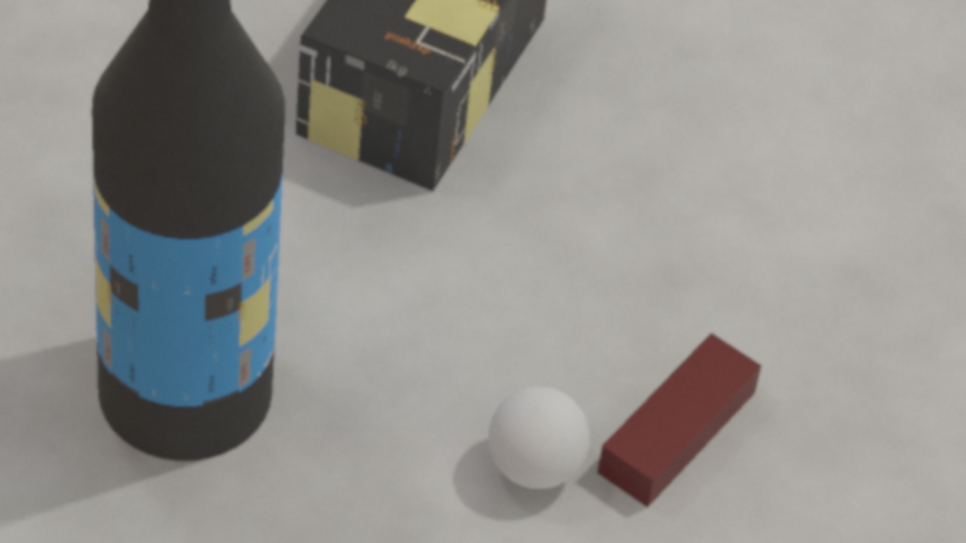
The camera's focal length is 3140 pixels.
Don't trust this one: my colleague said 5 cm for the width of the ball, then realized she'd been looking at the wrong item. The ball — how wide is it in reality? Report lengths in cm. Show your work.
Depth: about 131.3 cm
Endpoints: (489, 437), (588, 437)
Size in the image = 588 - 489 = 99 px
Actual size = depth * size in the image / focal length = 131.3 * 99 / 3140 = 4.1 cm
